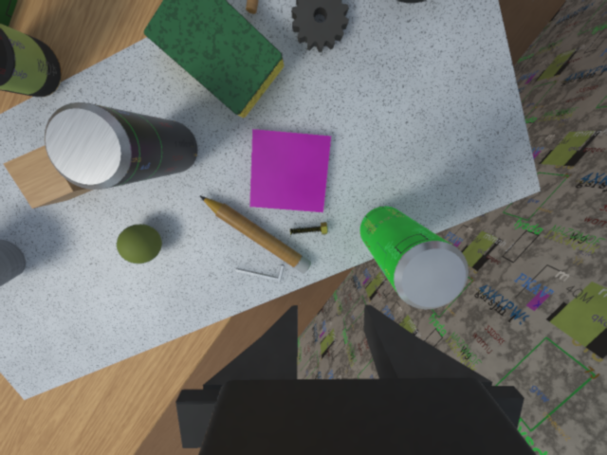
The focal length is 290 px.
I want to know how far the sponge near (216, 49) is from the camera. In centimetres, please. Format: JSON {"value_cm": 25.4}
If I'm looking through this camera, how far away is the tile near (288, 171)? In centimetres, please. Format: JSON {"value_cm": 30.8}
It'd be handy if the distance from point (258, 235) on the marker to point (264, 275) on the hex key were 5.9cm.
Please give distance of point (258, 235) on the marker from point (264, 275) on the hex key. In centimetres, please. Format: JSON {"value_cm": 5.4}
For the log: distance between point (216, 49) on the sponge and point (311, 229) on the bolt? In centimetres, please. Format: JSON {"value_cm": 19.2}
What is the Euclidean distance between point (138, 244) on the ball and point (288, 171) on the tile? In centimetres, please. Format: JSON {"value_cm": 16.9}
